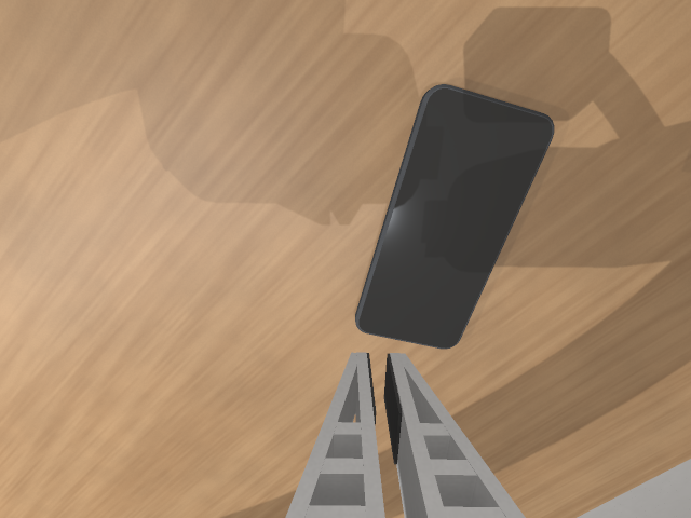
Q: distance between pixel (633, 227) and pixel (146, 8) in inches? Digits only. 11
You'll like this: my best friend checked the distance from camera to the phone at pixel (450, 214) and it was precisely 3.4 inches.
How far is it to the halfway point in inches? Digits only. 1.7
